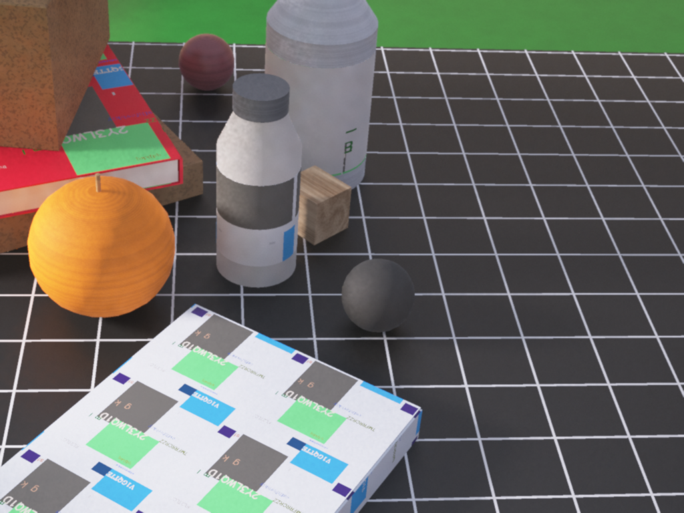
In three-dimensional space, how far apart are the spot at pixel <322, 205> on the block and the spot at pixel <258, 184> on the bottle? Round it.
Roughly 7 centimeters

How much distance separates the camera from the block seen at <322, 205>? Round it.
Roughly 69 centimeters

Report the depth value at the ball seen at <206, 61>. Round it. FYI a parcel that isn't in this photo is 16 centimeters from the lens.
Roughly 82 centimeters

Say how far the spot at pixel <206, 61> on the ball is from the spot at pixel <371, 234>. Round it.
Roughly 20 centimeters

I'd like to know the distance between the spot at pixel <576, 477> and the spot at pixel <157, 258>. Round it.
Roughly 24 centimeters

